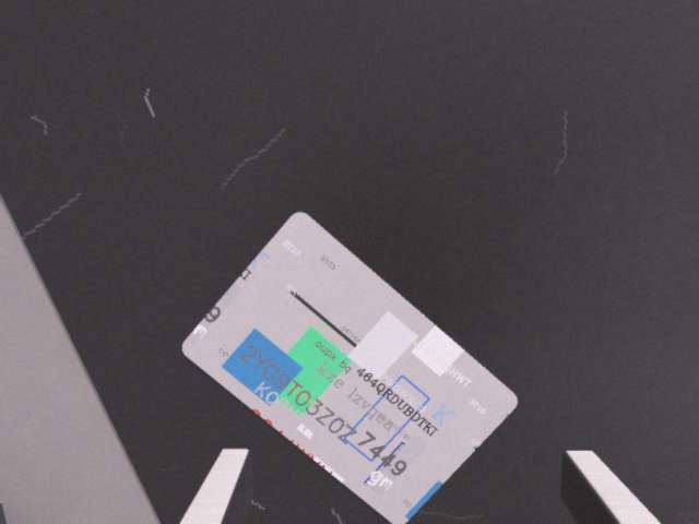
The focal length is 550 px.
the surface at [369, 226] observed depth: 155 mm
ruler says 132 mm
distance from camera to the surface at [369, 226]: 132 mm
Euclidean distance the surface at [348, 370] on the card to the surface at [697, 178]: 96 mm
